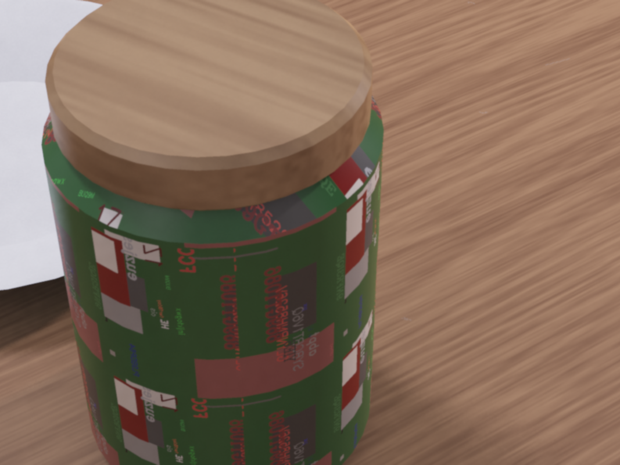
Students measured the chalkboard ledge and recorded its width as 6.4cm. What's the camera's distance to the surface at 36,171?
45.6cm

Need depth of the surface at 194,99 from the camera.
28.6cm

